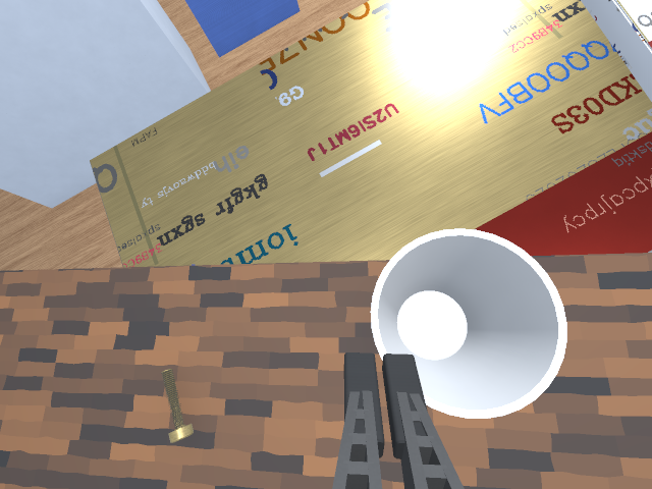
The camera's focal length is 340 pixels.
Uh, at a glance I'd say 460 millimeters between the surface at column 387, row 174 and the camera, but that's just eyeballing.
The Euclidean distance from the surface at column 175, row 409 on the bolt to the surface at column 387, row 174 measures 231 millimeters.
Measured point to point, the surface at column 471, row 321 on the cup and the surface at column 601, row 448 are 100 millimeters apart.
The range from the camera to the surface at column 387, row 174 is 265 millimeters.
